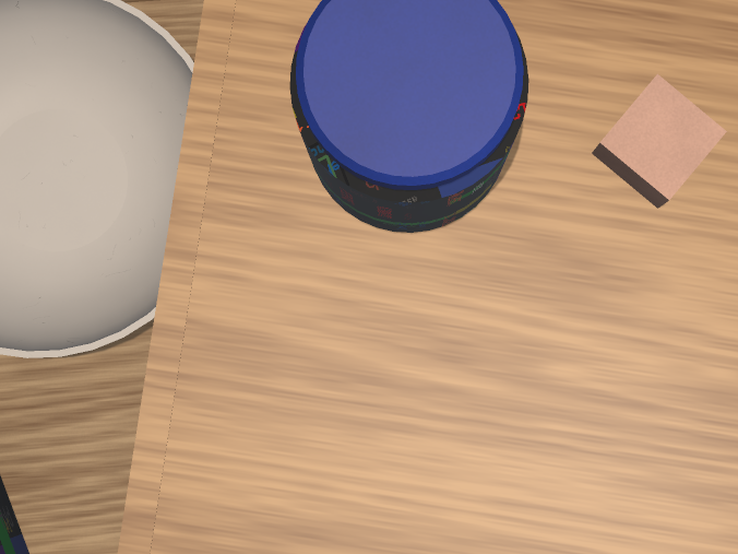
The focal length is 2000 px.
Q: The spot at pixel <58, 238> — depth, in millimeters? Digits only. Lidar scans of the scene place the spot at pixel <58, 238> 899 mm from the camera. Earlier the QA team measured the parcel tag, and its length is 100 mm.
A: 899
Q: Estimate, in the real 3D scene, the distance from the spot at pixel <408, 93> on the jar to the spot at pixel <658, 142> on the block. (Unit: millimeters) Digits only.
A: 117
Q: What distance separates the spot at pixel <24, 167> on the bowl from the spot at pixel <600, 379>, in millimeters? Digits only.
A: 390
